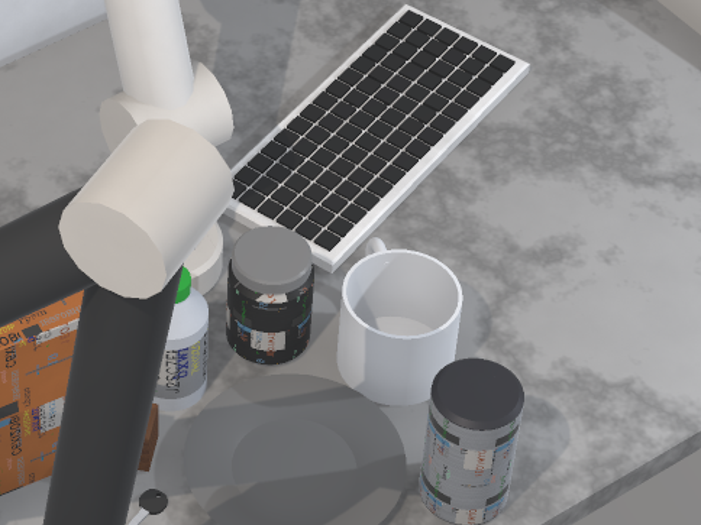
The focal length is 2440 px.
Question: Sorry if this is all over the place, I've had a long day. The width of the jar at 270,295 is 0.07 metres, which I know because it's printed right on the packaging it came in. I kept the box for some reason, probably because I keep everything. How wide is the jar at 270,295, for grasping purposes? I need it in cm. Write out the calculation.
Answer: Actual size = 7.0 cm (from the question)
So the width is 7.0 cm.
